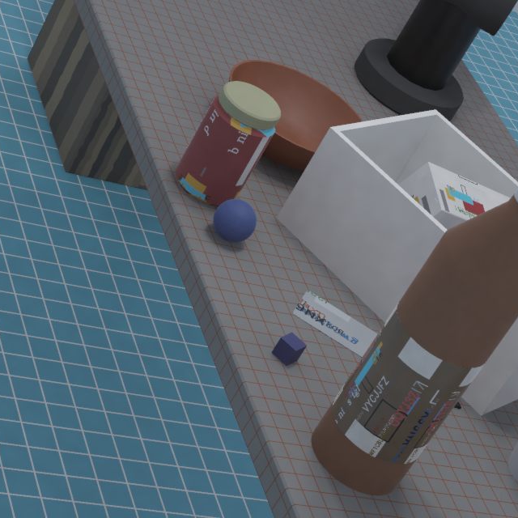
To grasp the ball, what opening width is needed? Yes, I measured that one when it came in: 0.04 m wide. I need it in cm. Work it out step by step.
True size ≈ 4.0 cm (from the question)
There's nothing to calculate: the width is 4.0 cm.
